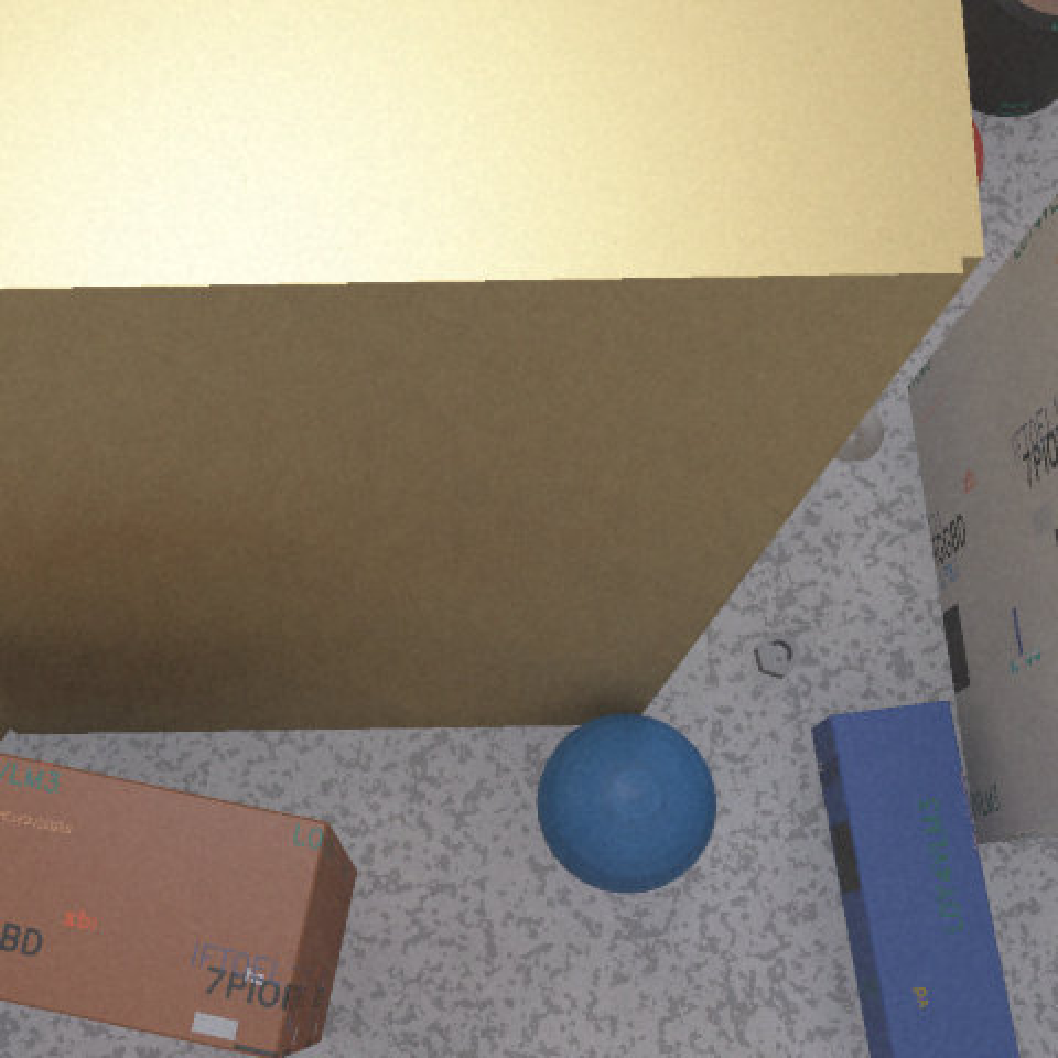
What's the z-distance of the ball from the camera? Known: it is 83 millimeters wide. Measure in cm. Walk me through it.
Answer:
Actual size ≈ 8.3 cm (as stated)
Endpoints: (538, 804), (715, 804)
Size in pixels = 715 - 538 = 177 px
Focal length ≈ 1920 px
Depth = focal length × actual size / size in pixels = 1920 × 8.3 / 177 = 90.0 cm
